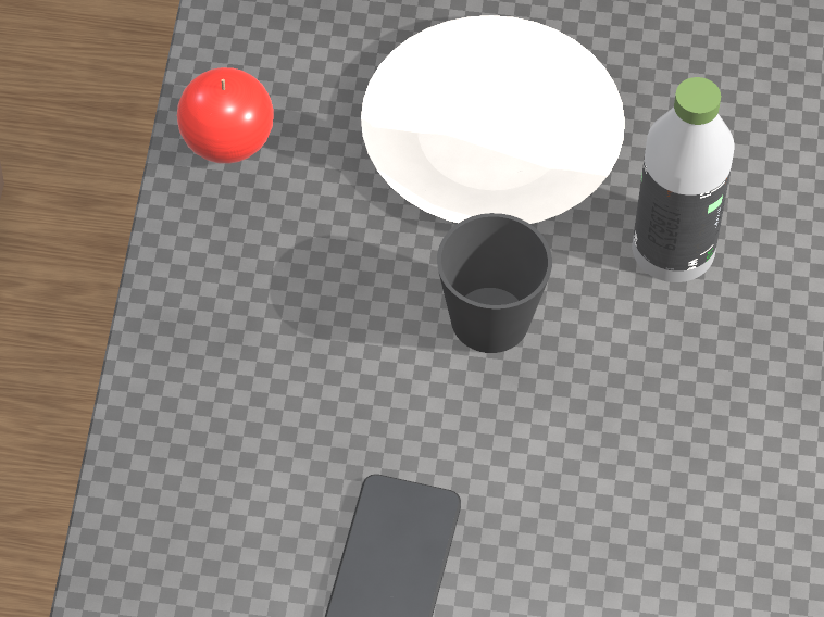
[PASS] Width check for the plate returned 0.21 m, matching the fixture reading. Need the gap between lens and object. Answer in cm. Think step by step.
Physical size: about 21.0 cm, as given
Edge pixels: (361, 117), (624, 121)
Size in the image = sqrt((624 - 361)^2 + (121 - 117)^2) = 263 px
Focal length: about 2960 px
Depth = focal length * physical size / size in the image = 2960 * 21.0 / 263 = 236.3 cm
